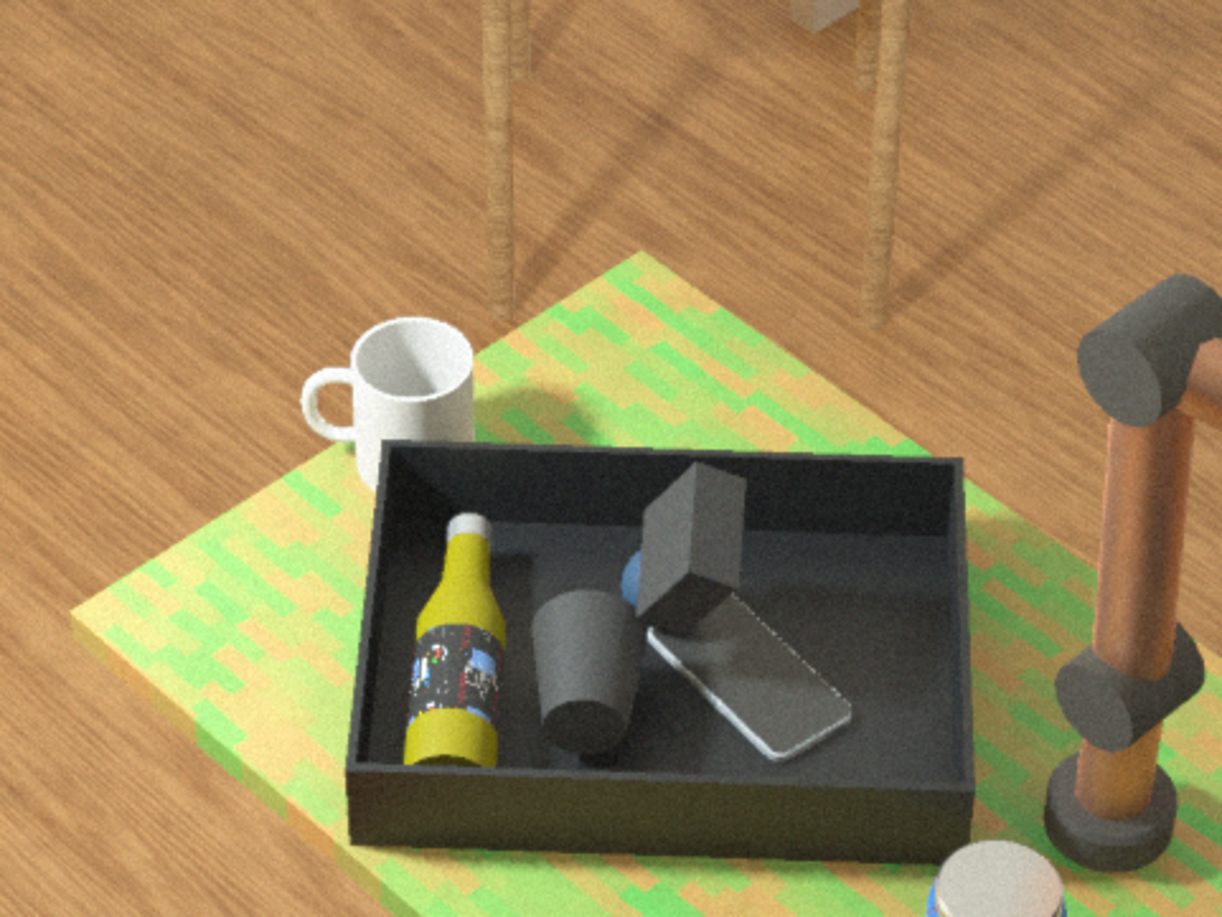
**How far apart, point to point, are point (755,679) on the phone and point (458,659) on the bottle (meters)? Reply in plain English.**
It's about 0.21 m.

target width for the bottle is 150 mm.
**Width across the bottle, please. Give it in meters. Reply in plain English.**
0.06 m

